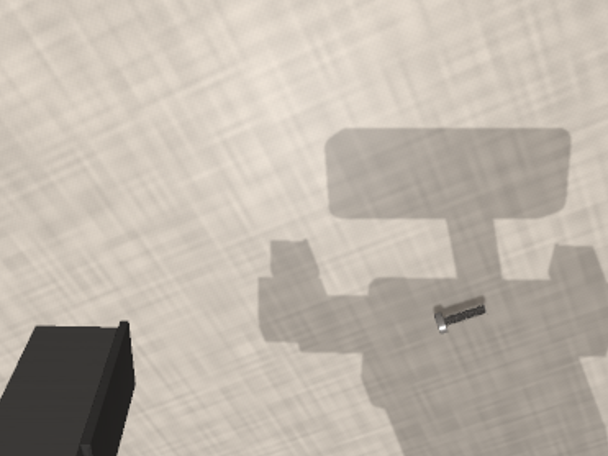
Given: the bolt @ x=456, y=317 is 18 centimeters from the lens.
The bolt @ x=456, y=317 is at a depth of 18 centimeters.
